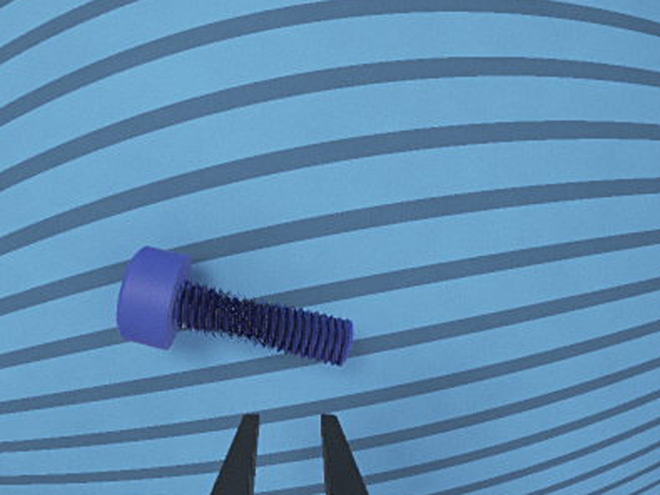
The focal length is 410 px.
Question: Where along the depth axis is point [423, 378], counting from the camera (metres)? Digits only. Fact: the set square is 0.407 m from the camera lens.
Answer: 0.192

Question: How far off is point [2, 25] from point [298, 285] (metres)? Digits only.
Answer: 0.186

